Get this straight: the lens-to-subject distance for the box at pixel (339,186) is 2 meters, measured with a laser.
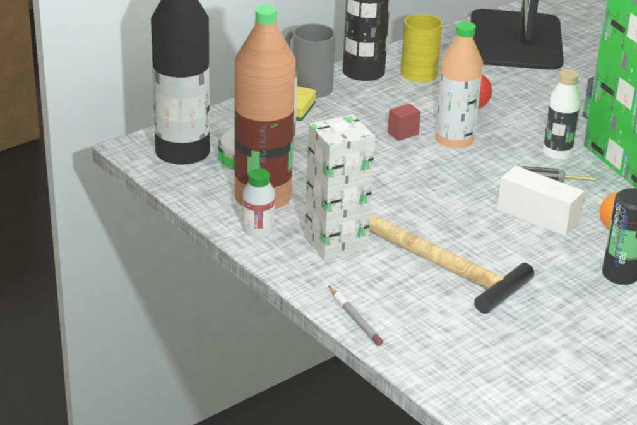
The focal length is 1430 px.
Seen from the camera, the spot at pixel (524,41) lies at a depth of 2.65 meters.
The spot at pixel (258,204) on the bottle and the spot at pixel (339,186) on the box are 0.14 meters apart.
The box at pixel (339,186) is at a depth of 2 meters.
